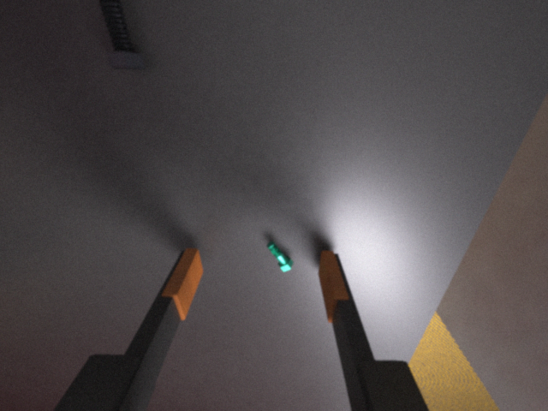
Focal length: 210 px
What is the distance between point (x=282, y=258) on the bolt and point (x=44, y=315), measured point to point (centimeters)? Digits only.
24.7
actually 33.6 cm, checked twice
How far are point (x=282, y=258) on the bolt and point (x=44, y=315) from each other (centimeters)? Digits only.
33.6
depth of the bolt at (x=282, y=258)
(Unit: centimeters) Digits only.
19.7
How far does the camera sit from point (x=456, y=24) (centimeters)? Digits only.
11.7
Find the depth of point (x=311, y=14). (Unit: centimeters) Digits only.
11.8
